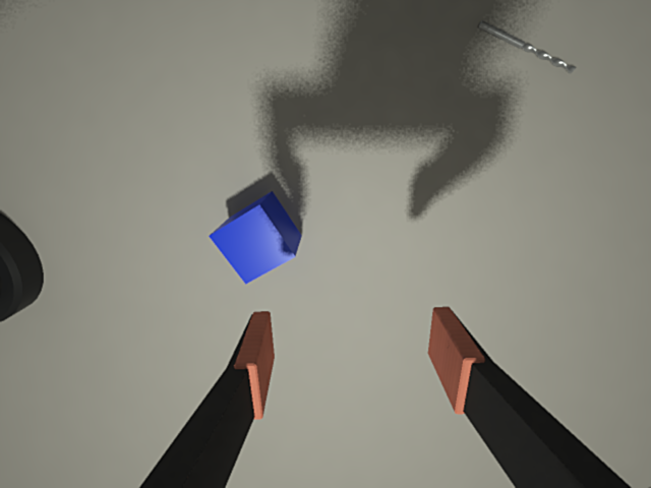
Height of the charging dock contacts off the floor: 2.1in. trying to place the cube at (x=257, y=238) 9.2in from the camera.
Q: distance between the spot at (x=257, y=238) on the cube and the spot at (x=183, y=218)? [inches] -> 2.7in
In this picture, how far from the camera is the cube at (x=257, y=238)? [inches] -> 7.1in
